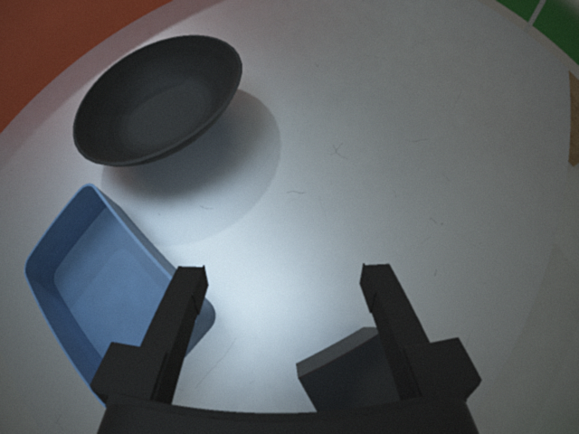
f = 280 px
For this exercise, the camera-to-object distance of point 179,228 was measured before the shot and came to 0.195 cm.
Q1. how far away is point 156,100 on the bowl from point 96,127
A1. Close to 0.068 m.

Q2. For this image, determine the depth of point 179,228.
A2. I think there's been a mix-up: it looks like 0.195 m, not 0.195 cm.

